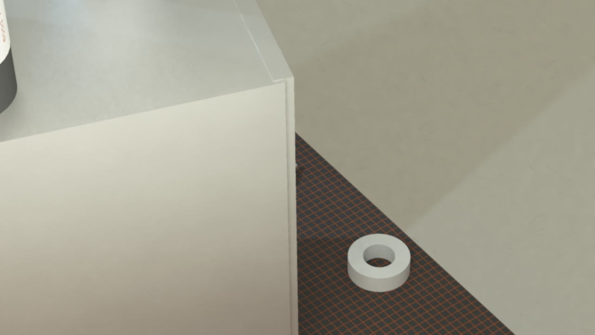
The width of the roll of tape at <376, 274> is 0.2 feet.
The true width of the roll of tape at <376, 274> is 0.2 feet.
